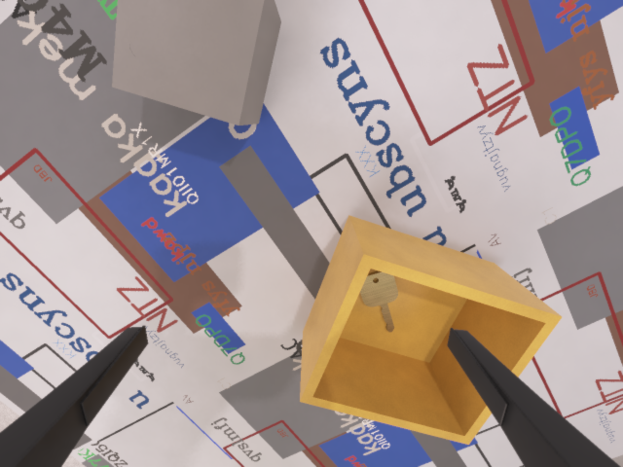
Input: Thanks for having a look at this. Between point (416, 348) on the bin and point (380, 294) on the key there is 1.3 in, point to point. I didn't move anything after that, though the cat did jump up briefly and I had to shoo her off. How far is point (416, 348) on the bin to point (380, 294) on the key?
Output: 1.3 in
